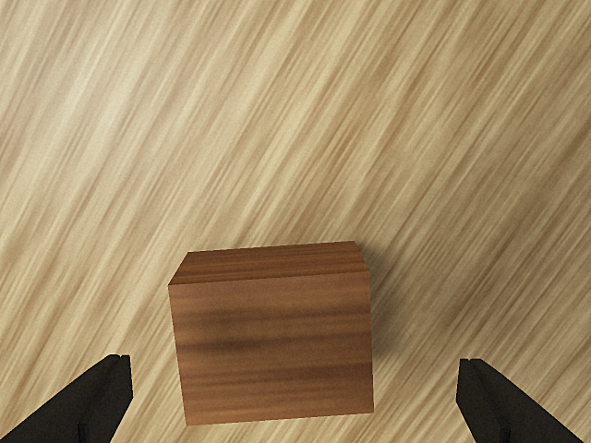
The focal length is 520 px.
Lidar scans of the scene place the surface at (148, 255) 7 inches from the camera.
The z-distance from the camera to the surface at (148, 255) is 7 inches.
